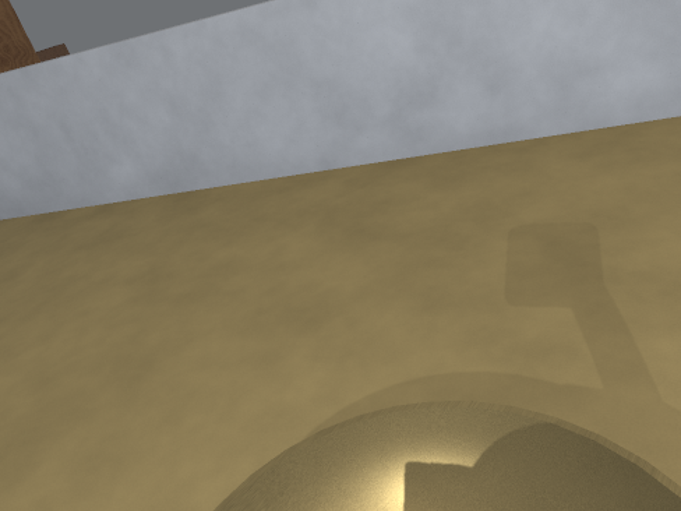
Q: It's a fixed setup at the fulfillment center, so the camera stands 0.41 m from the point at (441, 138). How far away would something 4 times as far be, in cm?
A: It works out to 164 cm.
